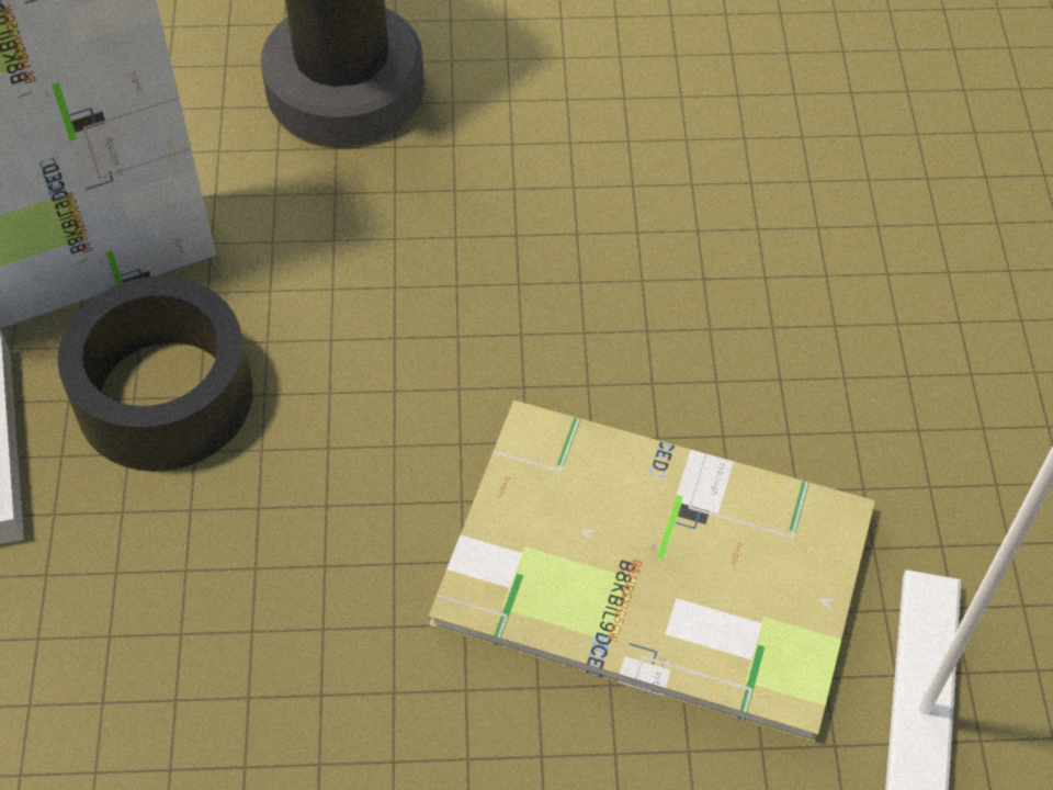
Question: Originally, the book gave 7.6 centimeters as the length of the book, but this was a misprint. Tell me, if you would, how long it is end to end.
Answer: 21.3 centimeters

